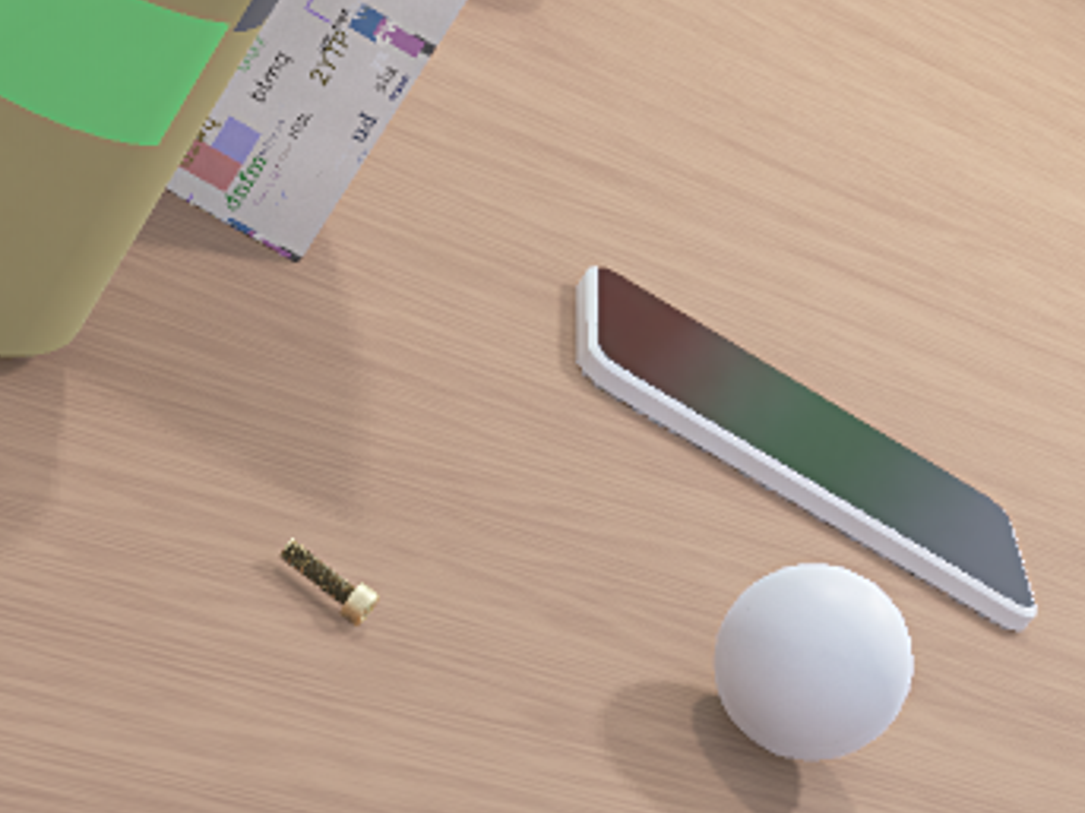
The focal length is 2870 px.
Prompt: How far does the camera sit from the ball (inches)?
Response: about 23.9 in

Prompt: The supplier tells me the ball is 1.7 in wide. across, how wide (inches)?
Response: 1.7 in

